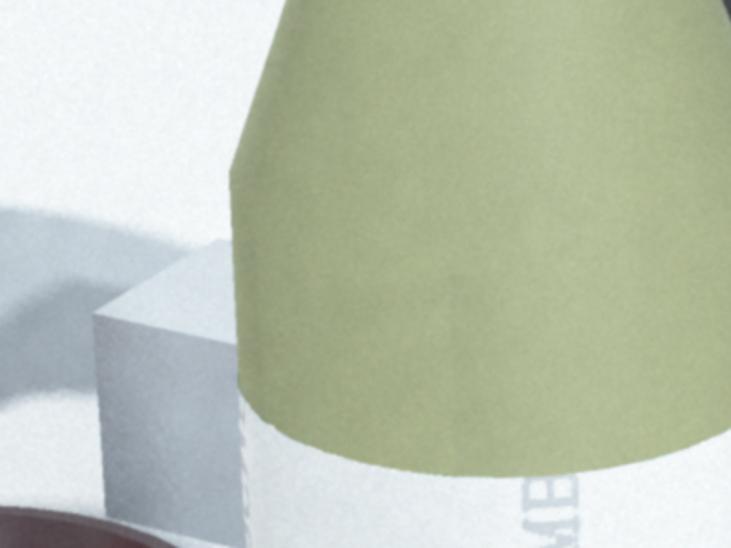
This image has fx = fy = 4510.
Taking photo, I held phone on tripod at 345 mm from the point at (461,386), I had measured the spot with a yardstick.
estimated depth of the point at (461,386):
345 mm.
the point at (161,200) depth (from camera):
639 mm.
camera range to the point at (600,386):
346 mm.
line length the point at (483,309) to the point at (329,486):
22 mm.
